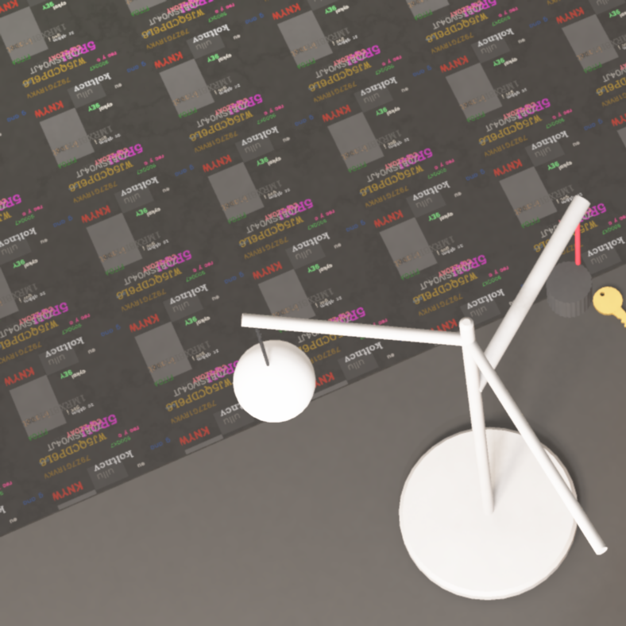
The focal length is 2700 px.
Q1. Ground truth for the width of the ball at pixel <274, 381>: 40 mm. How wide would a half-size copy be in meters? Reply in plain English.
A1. Going by the figure you gave, it's 0.02 m.

